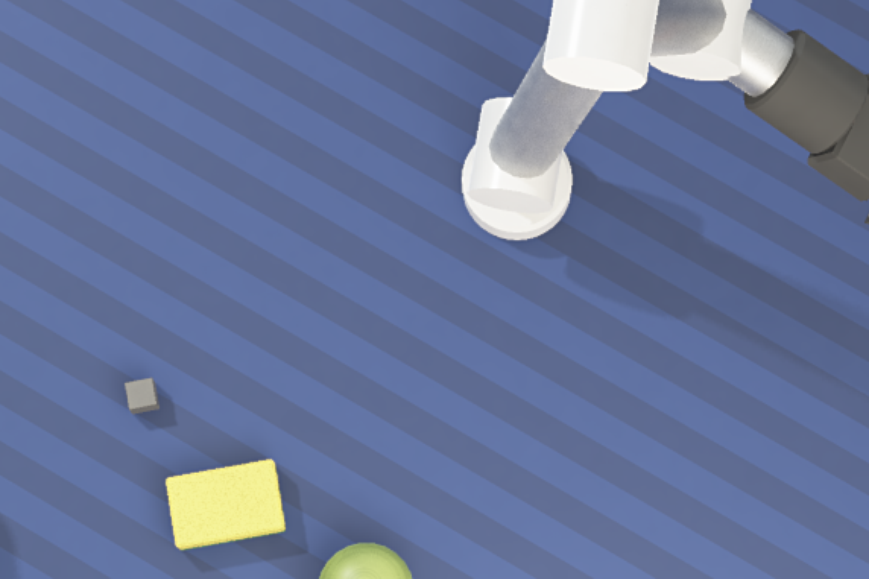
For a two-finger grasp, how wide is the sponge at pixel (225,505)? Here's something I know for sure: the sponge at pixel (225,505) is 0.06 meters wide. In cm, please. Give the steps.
True size = 6.0 cm (your figure)
Answer: 6.0 cm
